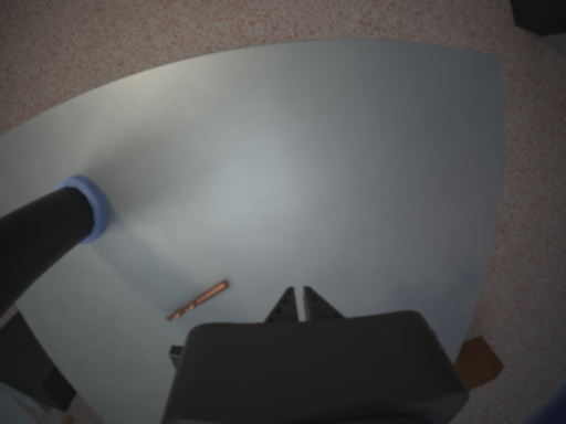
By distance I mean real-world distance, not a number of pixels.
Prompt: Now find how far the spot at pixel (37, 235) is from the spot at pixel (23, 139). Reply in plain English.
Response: About 0.213m.

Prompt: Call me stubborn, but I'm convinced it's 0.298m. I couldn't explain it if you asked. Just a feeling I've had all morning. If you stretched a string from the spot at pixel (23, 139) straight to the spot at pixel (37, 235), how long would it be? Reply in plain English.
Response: I'd say 0.213m.

